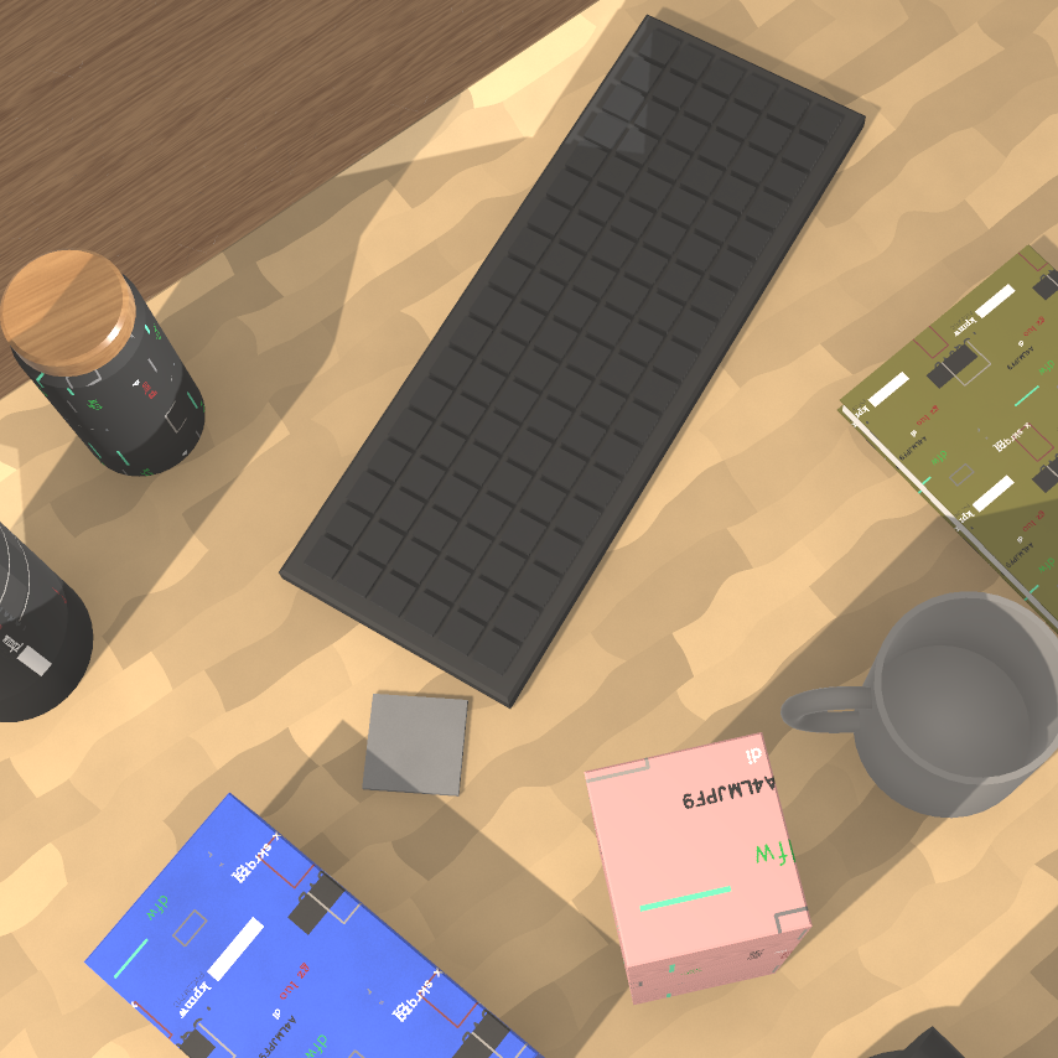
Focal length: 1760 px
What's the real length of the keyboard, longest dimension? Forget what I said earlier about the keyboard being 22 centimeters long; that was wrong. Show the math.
Depth ≈ 87.6 cm
Edges: (394, 641), (746, 61)
Size in pixels = sqrt((746 - 394)^2 + (641 - 61)^2) = 678 px
Physical size = depth * size in pixels / focal length = 87.6 * 678 / 1760 = 33.7 cm
